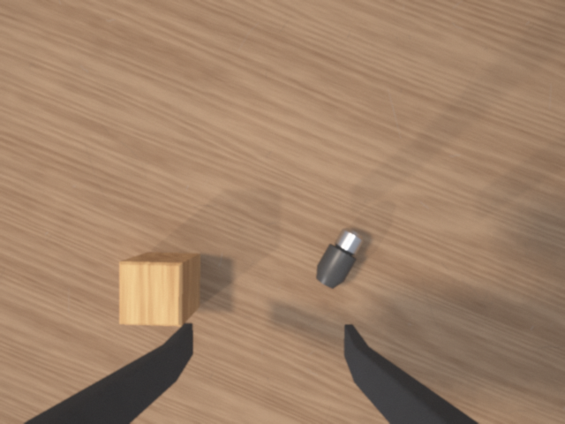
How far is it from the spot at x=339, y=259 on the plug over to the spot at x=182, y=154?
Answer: 12.1 cm
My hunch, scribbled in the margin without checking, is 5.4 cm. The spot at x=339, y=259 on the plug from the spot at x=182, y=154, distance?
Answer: 12.1 cm
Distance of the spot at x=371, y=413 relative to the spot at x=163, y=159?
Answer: 21.6 cm
